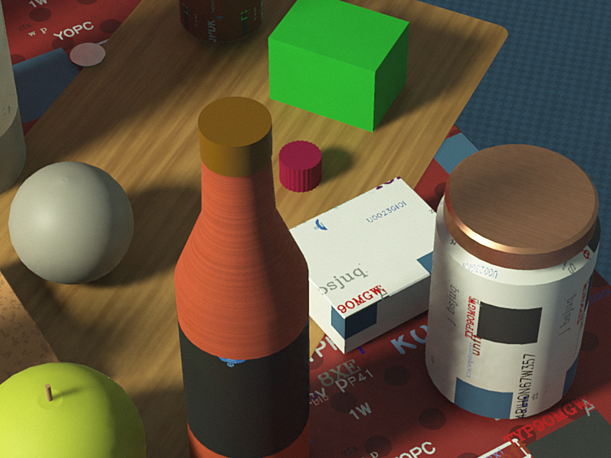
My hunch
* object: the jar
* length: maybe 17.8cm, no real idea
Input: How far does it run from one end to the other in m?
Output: Around 0.143 meters long.
